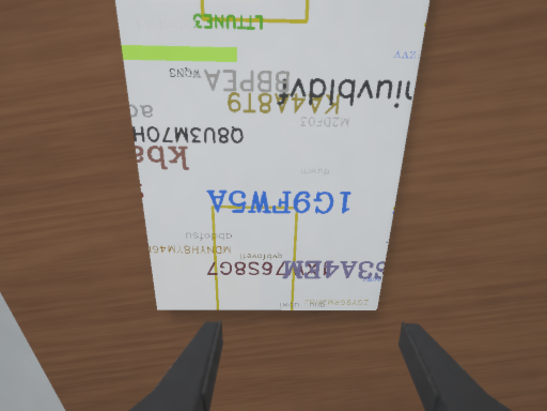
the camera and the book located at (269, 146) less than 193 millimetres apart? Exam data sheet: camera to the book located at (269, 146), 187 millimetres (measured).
yes
